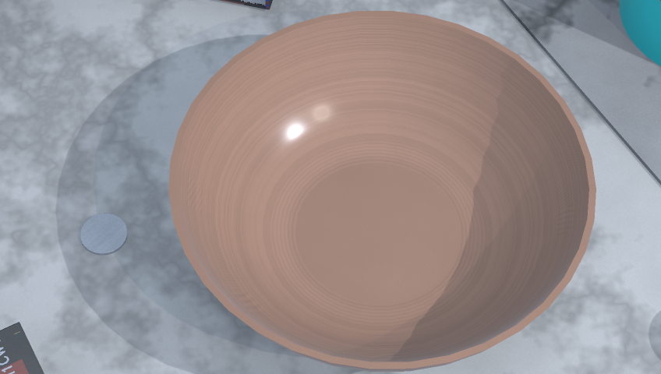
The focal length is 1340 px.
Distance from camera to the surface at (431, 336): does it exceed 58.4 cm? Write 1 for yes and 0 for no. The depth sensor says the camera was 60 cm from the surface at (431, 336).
1.
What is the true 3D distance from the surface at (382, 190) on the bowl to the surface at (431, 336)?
8.6 cm.
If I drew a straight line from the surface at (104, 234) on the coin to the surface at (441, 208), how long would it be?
16.2 cm.
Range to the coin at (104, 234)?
64 cm.
